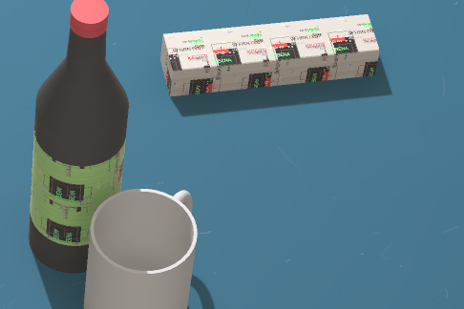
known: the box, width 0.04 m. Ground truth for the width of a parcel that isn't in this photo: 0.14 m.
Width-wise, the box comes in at 0.04 m.
